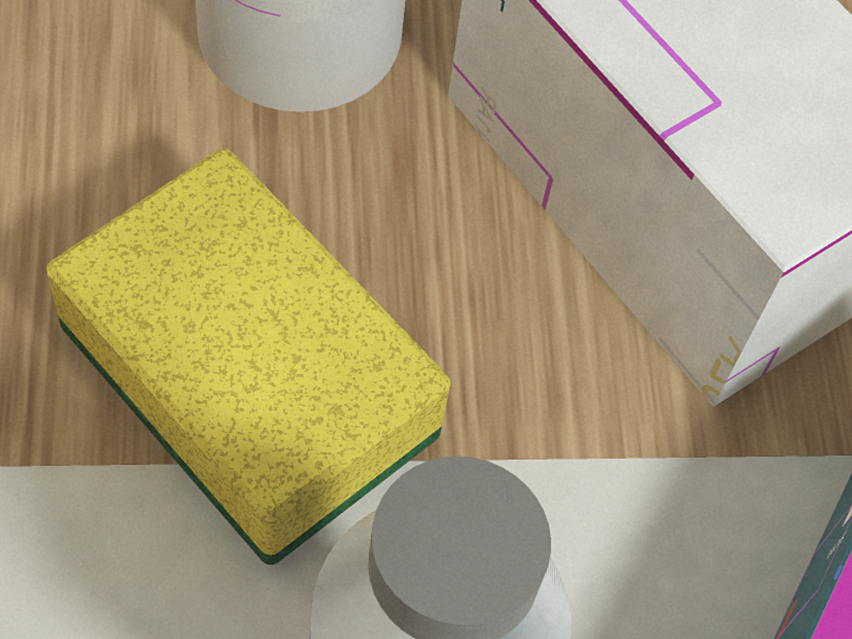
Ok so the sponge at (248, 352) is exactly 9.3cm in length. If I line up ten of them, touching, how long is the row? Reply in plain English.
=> Going by the figure you gave, it's 93cm.
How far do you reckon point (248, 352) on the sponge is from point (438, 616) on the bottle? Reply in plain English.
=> I get 14.4cm.
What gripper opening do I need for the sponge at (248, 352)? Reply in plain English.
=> 6.3cm wide.
